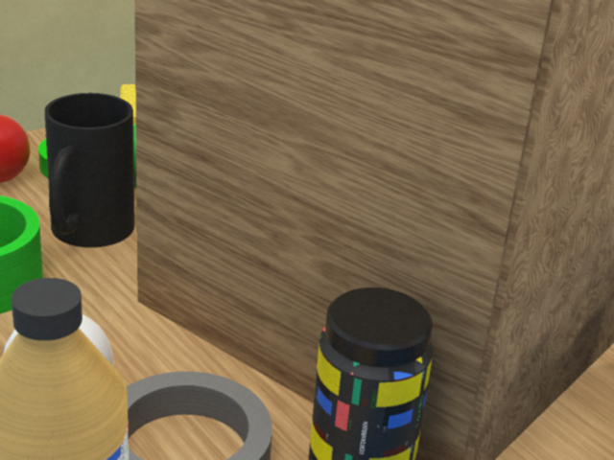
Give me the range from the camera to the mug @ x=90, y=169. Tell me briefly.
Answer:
Around 82.3 centimeters.
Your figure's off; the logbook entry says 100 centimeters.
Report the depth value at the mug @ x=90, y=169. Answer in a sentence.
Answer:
It's 100 centimeters, as stated.
